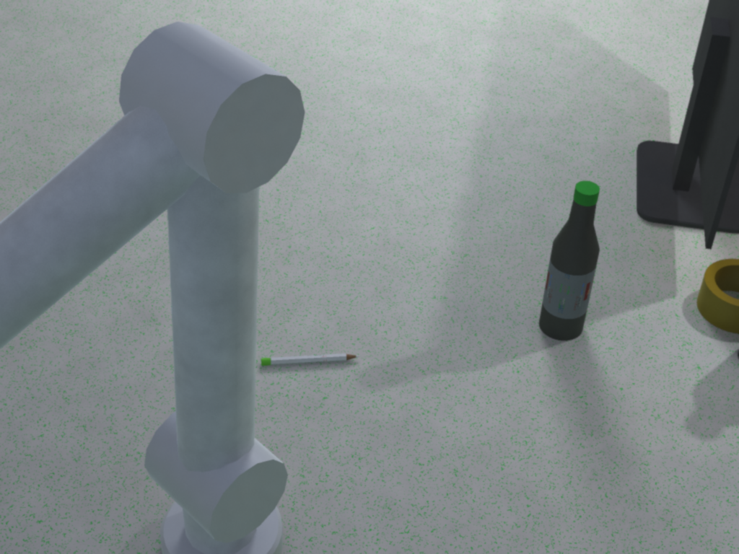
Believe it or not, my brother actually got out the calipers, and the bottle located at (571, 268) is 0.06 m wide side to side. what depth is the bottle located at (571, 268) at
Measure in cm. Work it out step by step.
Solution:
Actual size = 6.0 cm, as given
Opposite edges: (551, 256), (596, 265)
Apparent size = √((596 − 551)² + (265 − 256)²) = 46 px
Focal length ≈ 1110 px
Distance = focal length × actual size ÷ apparent size = 1110 × 6.0 ÷ 46 = 144.8 cm
